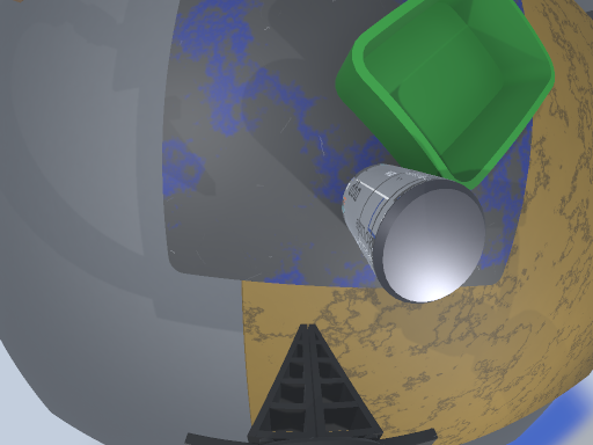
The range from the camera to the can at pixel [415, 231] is 0.118 meters.
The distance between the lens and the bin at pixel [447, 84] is 0.188 meters.
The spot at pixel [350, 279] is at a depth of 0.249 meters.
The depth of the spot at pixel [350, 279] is 0.249 meters.
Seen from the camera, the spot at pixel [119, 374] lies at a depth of 1.416 meters.
